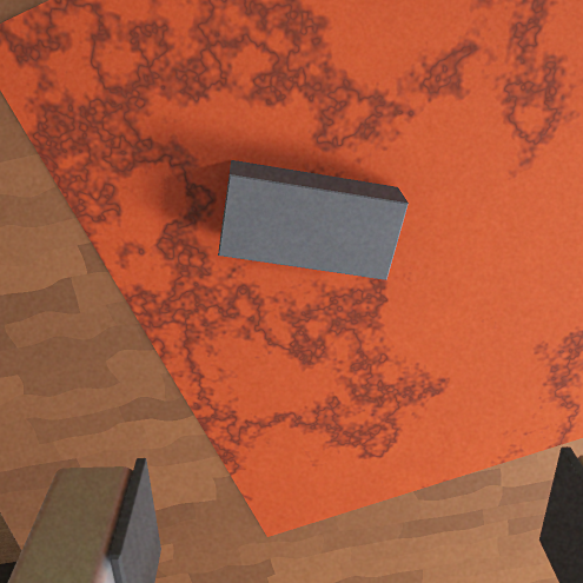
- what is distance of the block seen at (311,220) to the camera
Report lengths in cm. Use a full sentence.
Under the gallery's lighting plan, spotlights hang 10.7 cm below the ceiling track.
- The distance between the lens and the block seen at (311,220) is 25.8 cm.
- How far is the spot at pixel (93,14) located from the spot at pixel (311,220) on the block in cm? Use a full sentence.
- A string stretched from the spot at pixel (311,220) on the block to the spot at pixel (93,14) would measure 11.7 cm.
